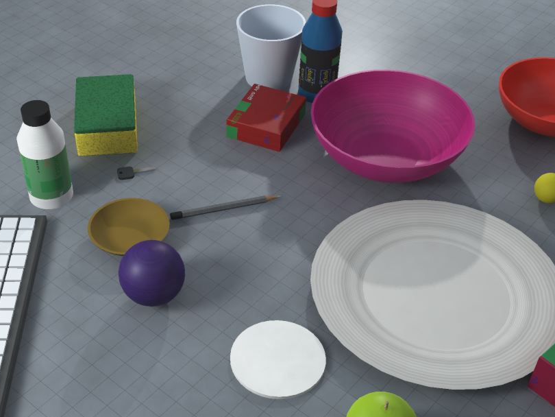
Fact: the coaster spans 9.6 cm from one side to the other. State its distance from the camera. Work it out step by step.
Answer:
True span = 9.6 cm (given)
Endpoints: (230, 359), (325, 359)
Span in the image = 325 − 230 = 95 px
Focal length ≈ 880 px
Distance from the camera = focal length × true span / span in the image = 880 × 9.6 / 95 = 88.9 cm
